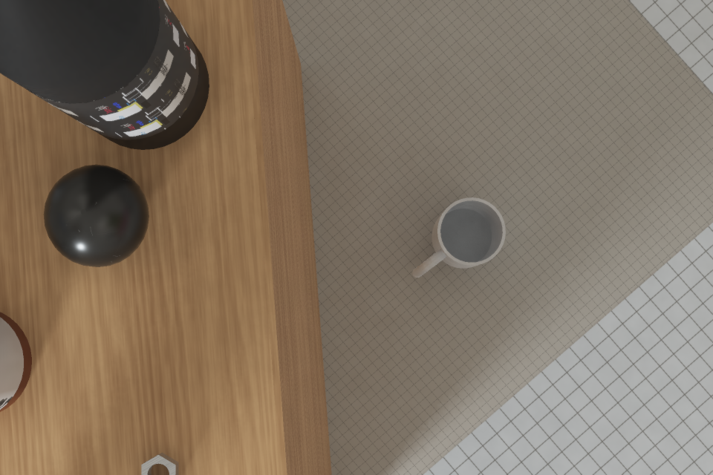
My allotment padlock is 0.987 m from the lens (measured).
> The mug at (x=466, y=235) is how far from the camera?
Around 1.169 m.
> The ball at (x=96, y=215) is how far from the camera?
Around 0.572 m.
